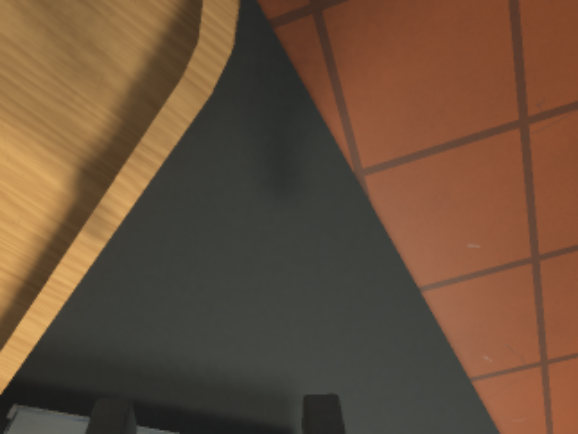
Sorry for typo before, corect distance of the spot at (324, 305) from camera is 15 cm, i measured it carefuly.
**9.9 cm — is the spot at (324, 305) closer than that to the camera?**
no

